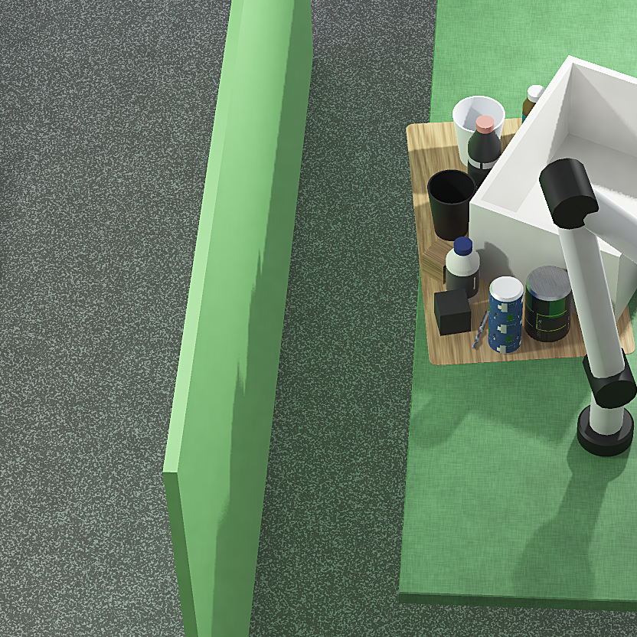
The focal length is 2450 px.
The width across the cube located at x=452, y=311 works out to 6 centimetres.
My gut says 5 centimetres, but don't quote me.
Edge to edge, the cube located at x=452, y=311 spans 6 centimetres.
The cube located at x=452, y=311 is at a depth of 390 centimetres.
